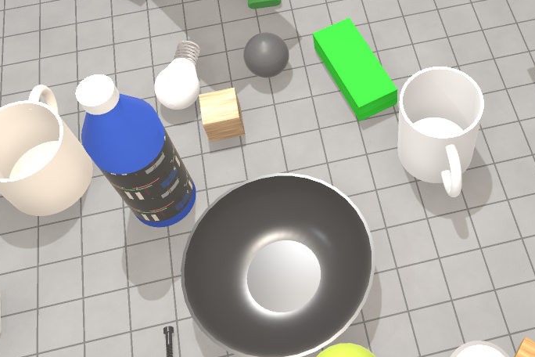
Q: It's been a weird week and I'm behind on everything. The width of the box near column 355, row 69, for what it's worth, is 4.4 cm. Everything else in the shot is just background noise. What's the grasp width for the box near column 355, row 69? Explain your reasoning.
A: True size ≈ 4.4 cm (as stated)
So the width is 4.4 cm.
